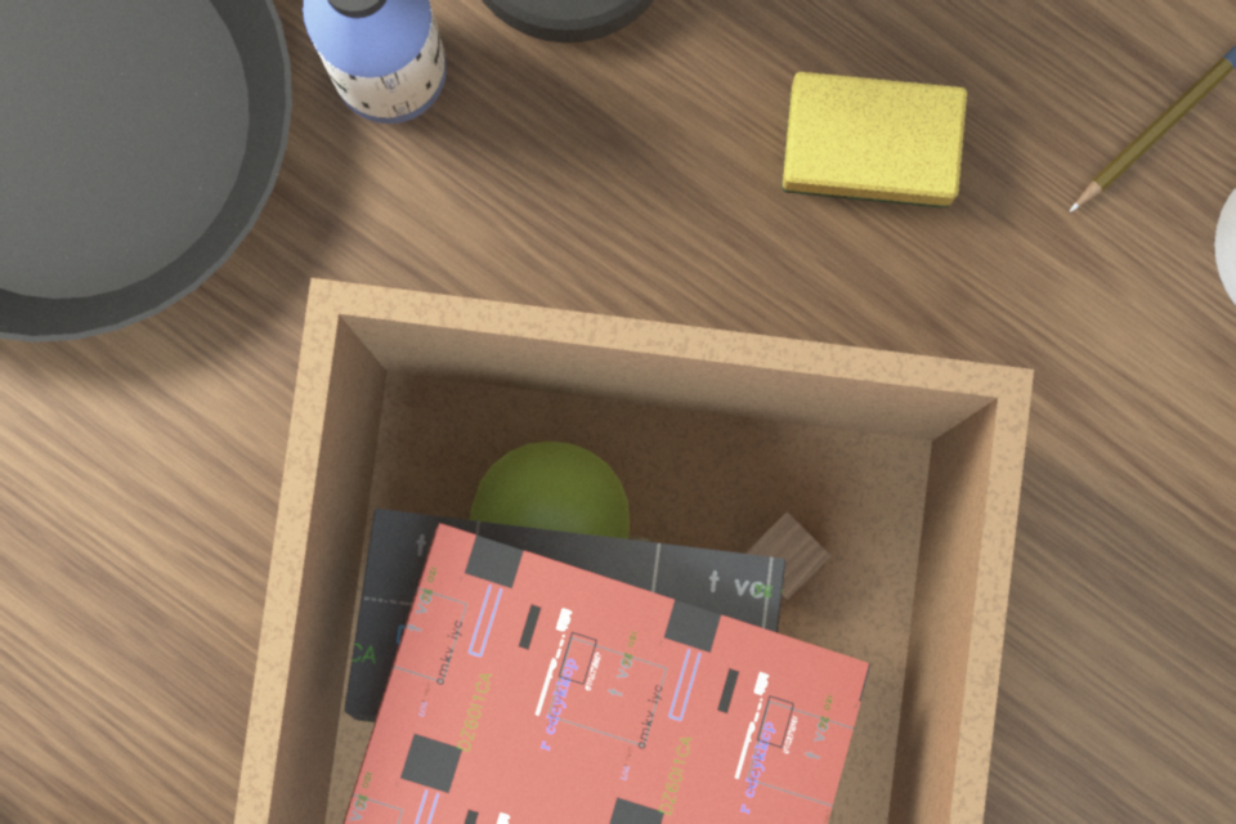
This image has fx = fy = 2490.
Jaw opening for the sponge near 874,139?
0.06 metres
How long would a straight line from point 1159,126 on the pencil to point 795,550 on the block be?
0.28 metres
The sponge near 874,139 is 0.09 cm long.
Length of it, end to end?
I think there's been a mix-up: it looks like 0.09 metres, not 0.09 cm.
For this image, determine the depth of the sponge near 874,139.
1.22 metres
